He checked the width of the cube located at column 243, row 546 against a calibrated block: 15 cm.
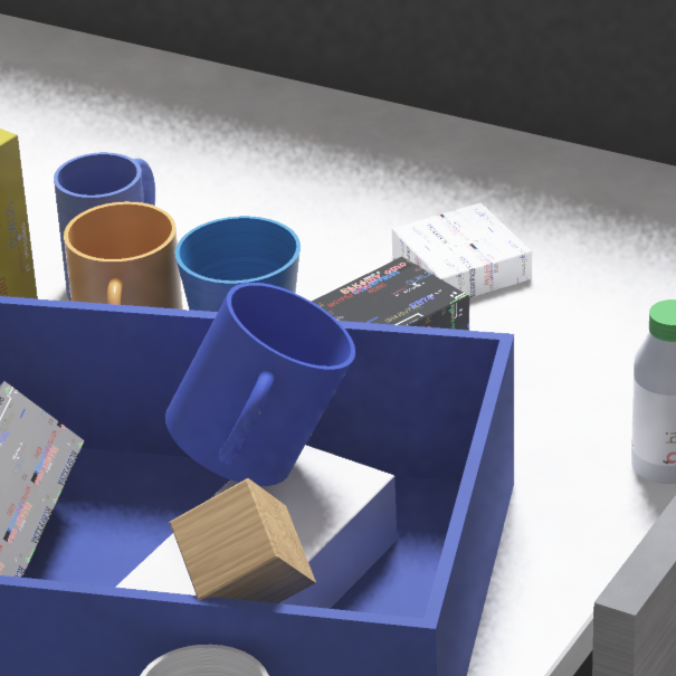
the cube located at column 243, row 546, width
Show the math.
Physical size = 15.0 cm (from the question)
No estimate is needed, so the answer is 15.0 cm.
